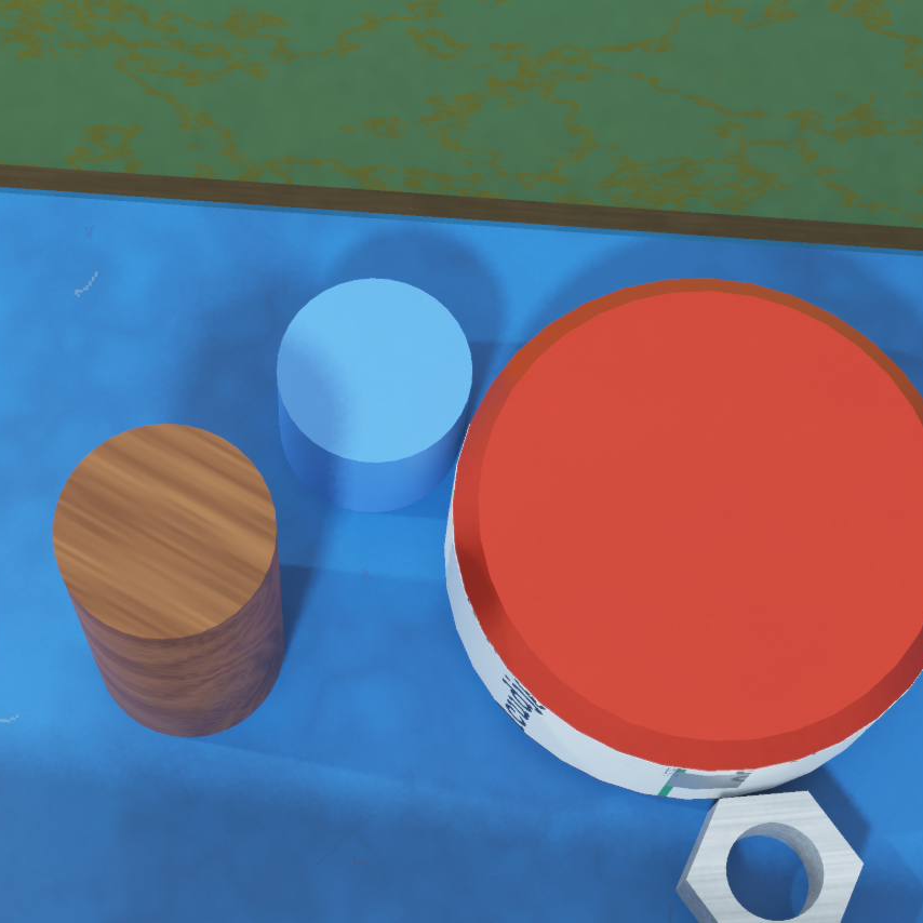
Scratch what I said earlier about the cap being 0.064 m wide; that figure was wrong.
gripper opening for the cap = 0.032 m
